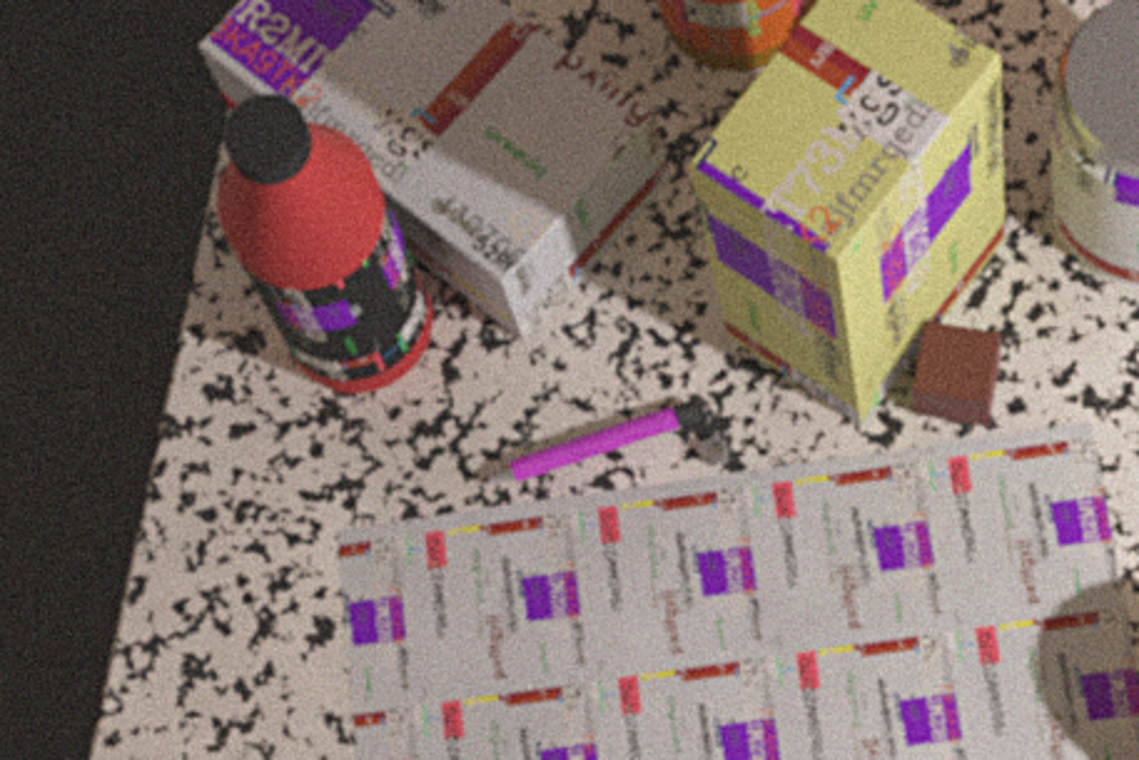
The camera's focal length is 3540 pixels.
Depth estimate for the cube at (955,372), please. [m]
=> Close to 1.35 meters.
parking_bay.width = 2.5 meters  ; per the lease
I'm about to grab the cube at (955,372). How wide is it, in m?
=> Around 0.03 meters, I'd say.
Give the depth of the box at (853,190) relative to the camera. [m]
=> 1.23 meters.
